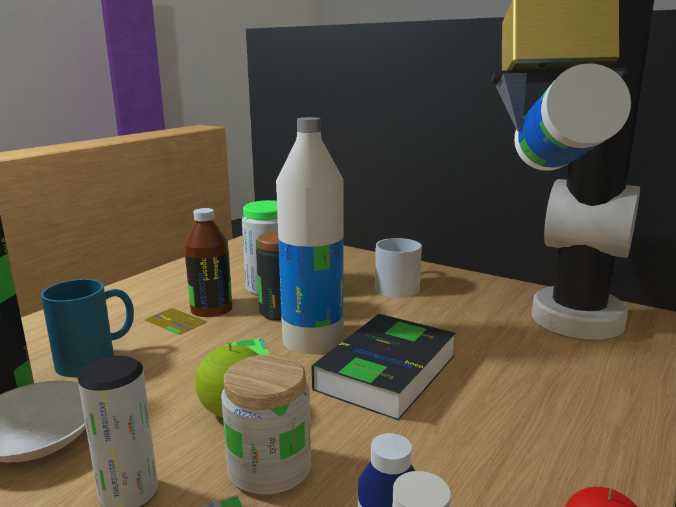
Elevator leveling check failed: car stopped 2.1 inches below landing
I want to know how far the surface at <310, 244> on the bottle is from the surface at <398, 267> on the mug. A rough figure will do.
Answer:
10 inches
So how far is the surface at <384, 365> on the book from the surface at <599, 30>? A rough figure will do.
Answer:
16 inches
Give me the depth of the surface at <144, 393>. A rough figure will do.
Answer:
20 inches
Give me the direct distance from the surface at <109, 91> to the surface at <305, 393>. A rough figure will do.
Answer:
139 inches
